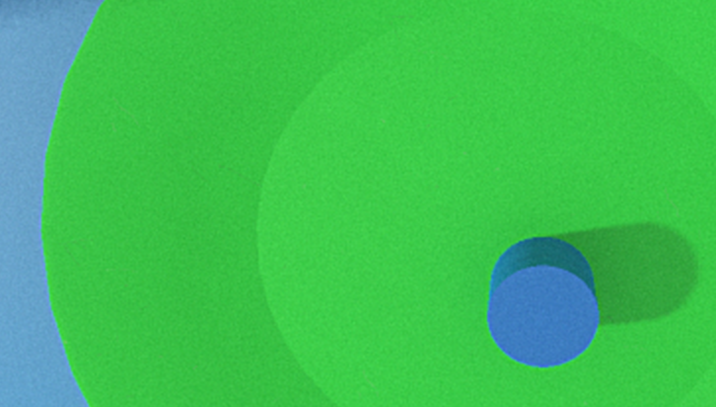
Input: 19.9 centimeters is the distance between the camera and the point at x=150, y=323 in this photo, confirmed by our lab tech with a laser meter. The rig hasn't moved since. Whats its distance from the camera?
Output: The answer is 19.9 centimeters.
